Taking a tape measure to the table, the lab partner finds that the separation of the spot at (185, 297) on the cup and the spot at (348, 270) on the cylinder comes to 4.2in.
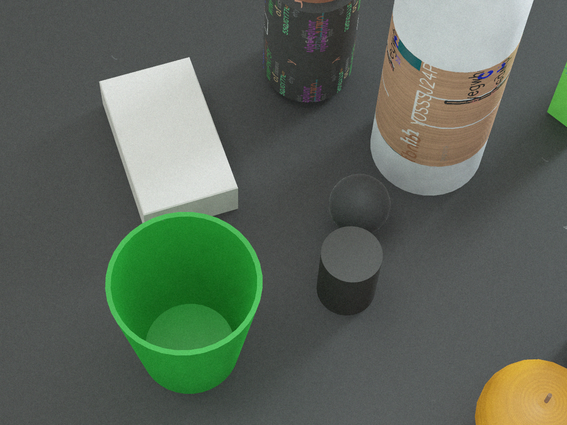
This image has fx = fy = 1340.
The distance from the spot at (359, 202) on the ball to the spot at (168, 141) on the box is 5.1in.
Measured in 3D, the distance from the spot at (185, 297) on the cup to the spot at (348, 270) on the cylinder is 4.2in.
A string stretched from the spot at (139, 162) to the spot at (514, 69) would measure 10.7in.
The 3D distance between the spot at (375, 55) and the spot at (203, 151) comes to 6in.
